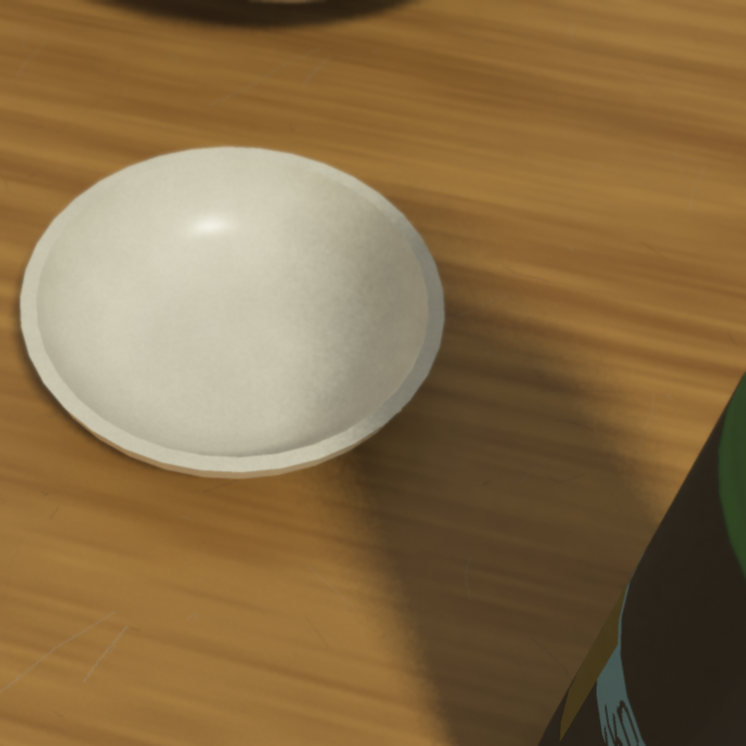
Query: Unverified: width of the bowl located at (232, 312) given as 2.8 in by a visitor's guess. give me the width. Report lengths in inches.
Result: 3.1
